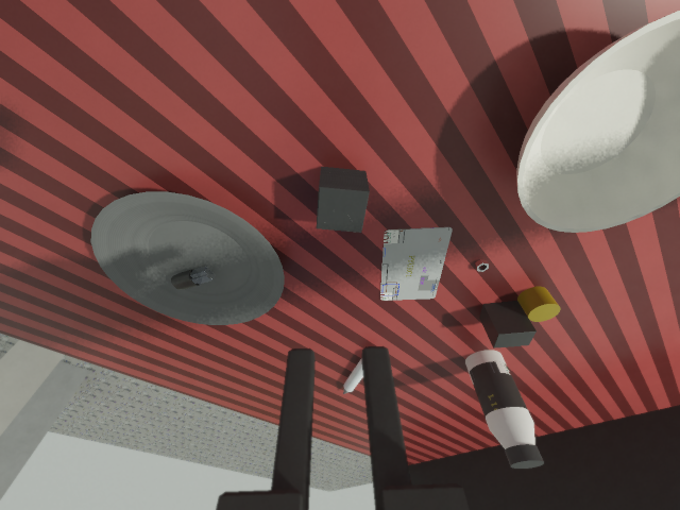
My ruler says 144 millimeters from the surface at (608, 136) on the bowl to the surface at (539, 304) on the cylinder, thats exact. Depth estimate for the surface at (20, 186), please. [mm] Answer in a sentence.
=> The camera depth at the surface at (20, 186) is 198 millimeters.
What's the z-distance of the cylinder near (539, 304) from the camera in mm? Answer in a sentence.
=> Relative to the camera, the cylinder near (539, 304) sits at a depth of 255 millimeters.
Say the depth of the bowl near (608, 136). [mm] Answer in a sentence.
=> The camera is separated from the bowl near (608, 136) by 174 millimeters.
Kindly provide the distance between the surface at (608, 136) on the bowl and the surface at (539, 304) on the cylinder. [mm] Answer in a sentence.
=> The distance from the surface at (608, 136) on the bowl to the surface at (539, 304) on the cylinder is 144 millimeters.
